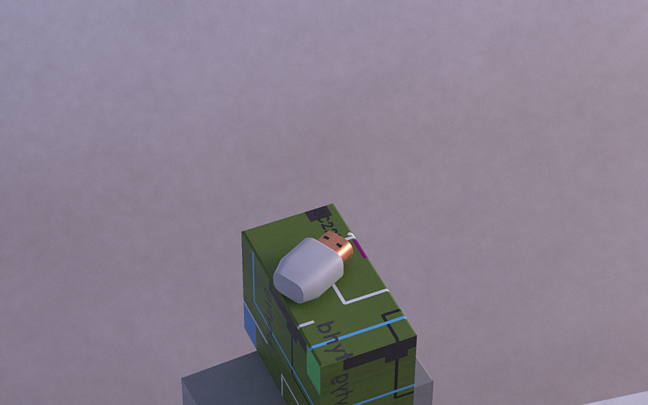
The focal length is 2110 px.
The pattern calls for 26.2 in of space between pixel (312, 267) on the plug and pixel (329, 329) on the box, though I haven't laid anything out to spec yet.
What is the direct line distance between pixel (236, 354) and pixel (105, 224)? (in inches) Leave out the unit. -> 5.6
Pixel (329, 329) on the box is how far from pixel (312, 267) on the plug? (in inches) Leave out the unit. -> 0.8
